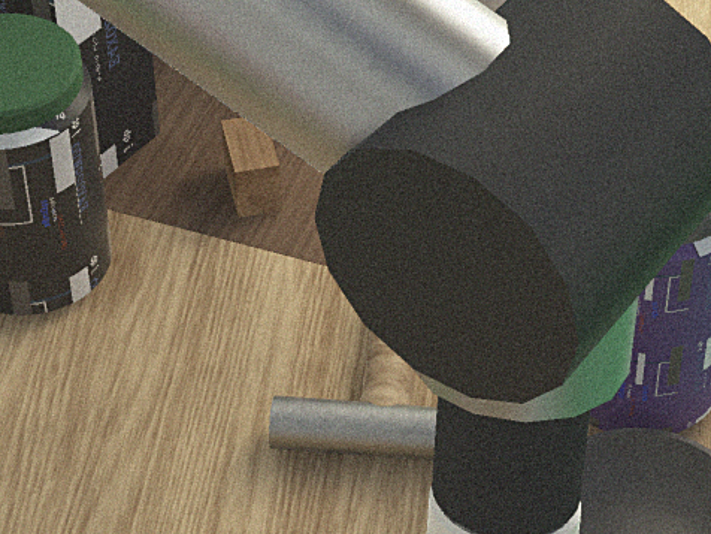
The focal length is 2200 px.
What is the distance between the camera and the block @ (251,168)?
120.7 centimetres

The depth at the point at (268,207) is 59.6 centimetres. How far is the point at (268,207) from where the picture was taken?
59.6 centimetres

